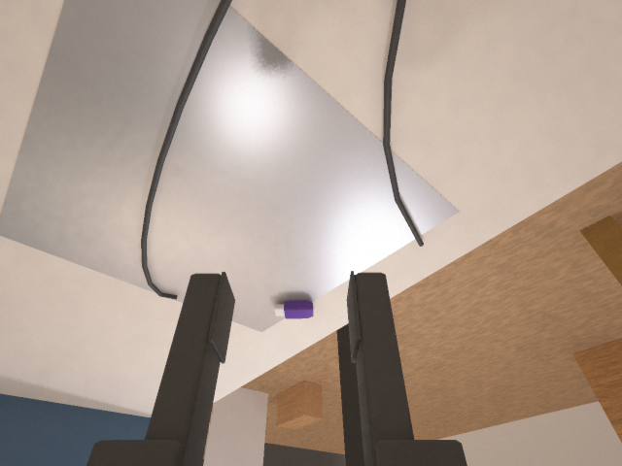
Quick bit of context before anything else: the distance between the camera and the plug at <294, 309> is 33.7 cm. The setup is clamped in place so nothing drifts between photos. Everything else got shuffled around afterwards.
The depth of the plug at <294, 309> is 33.7 cm.
